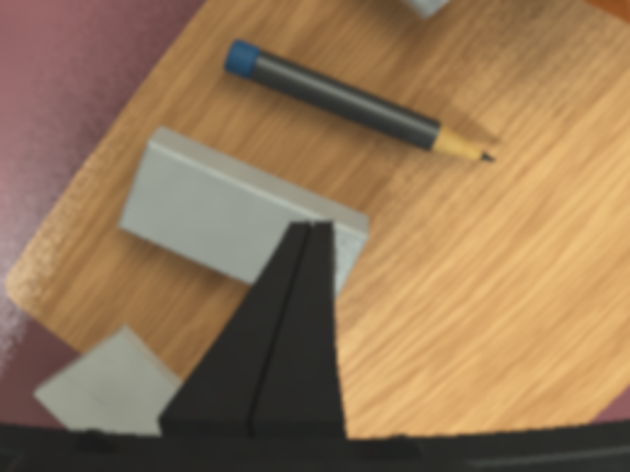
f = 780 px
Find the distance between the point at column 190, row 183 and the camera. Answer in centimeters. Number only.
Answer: 25.3
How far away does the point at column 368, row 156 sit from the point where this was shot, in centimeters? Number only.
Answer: 26.6
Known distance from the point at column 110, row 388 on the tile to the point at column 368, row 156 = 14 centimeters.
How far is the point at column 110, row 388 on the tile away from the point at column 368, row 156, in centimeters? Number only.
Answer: 14
